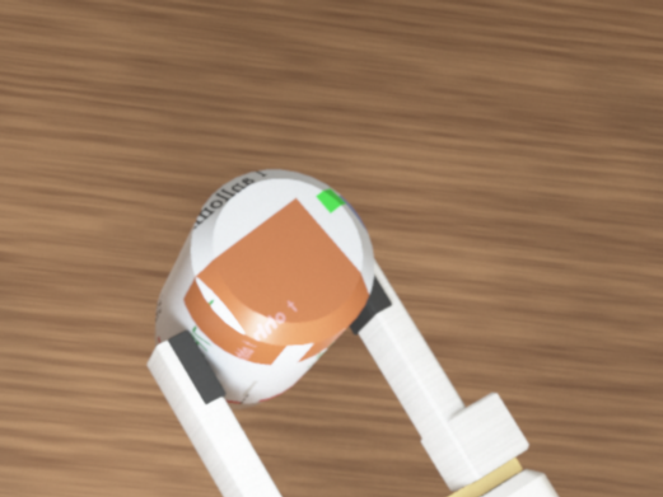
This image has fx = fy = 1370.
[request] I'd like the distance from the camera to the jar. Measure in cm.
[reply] 44.3 cm
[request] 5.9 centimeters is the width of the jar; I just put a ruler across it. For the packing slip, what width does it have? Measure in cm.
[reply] 5.9 cm
